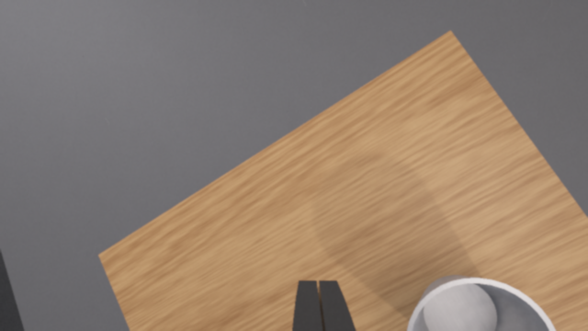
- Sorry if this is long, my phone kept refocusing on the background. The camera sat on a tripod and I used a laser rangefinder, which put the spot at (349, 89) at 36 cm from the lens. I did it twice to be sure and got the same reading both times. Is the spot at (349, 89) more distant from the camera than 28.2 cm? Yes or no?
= Yes
